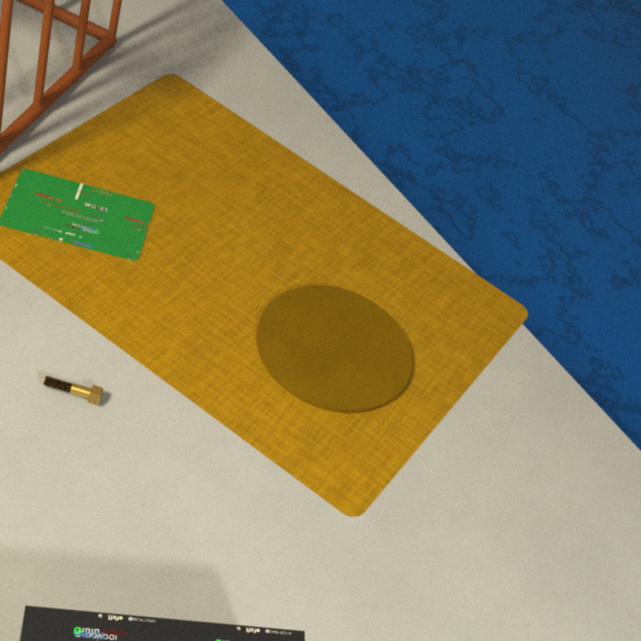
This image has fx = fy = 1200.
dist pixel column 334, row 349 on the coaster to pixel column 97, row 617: 0.269 meters
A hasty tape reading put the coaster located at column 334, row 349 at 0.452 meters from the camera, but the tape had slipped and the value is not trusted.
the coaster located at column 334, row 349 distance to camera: 0.72 meters
